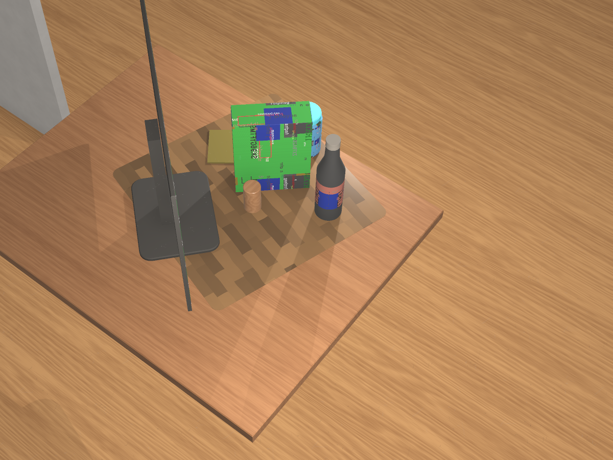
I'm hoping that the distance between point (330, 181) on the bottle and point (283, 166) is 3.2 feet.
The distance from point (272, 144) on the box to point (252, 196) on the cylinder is 0.4 feet.
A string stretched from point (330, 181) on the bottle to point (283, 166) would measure 0.5 feet.
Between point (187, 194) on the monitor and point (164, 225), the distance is 0.3 feet.
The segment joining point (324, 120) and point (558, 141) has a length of 2.7 feet.
